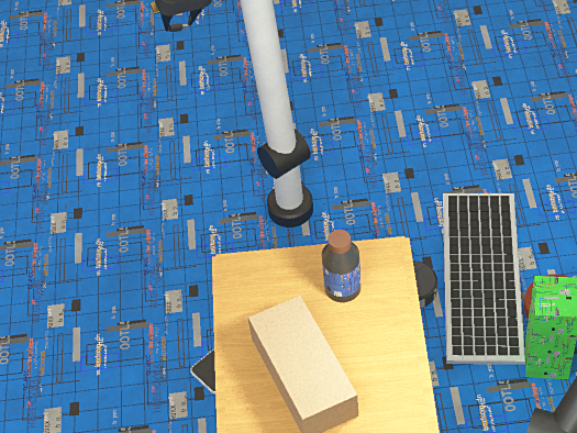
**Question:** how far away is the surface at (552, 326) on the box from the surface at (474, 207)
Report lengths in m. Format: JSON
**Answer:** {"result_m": 0.39}

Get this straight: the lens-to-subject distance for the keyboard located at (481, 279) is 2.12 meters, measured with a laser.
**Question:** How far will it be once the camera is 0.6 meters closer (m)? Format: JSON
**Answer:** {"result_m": 1.52}

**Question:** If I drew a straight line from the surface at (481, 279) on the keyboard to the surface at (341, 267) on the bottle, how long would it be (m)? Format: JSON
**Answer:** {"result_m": 0.57}

